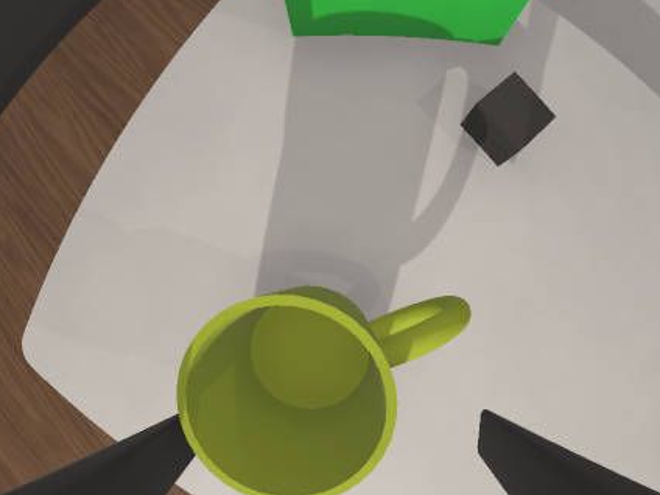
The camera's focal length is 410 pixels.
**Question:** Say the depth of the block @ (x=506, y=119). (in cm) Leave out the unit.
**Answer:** 17.6

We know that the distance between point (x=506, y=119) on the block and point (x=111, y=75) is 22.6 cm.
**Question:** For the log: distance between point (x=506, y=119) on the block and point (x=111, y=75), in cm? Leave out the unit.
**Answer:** 22.6

